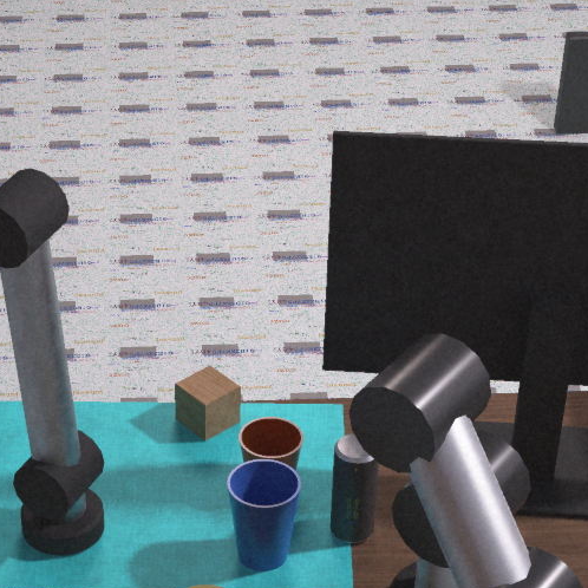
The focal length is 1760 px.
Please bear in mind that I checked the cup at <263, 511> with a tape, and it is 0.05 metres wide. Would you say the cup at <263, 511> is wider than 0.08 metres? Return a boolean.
false
